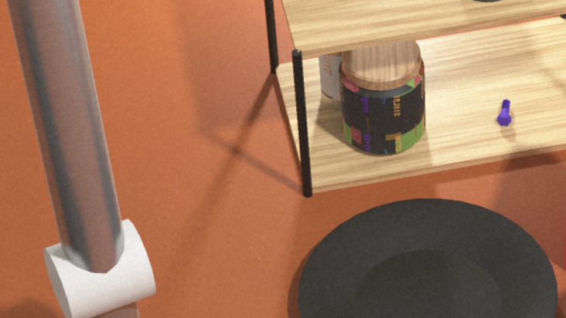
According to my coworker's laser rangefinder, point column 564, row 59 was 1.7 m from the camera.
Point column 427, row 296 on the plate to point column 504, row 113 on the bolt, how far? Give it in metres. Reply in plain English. I get 0.18 m.
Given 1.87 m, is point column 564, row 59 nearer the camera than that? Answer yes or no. yes
